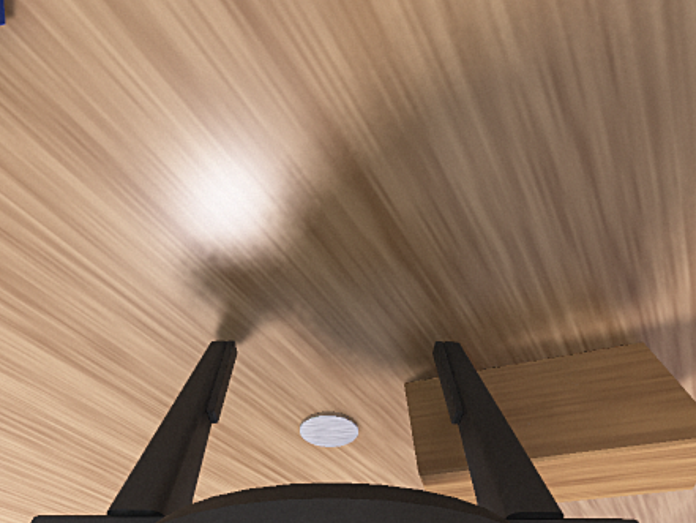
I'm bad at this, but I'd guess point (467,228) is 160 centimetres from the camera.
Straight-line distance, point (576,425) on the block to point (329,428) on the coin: 9 centimetres.
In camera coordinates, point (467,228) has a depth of 10 centimetres.
